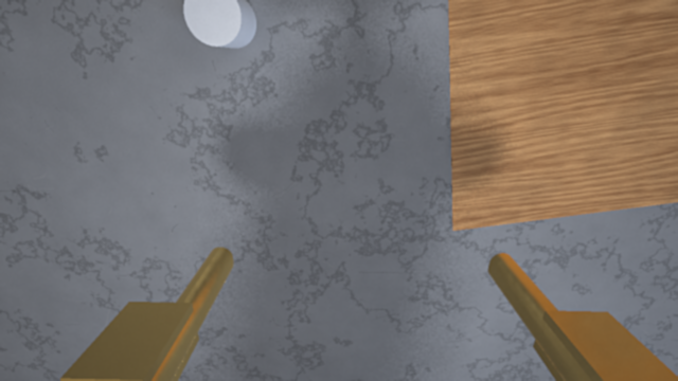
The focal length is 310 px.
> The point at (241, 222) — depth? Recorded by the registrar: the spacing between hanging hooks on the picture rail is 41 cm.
24.4 cm
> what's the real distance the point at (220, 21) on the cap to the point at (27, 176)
20 cm
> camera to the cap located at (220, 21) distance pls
16.2 cm
